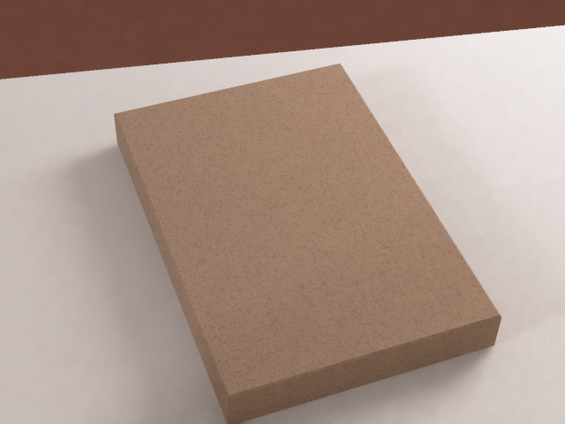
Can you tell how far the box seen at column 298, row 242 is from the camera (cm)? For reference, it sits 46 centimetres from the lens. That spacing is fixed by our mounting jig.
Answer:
The depth is 46 centimetres.
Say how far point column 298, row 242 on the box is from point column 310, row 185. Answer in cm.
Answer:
I get 3 centimetres.
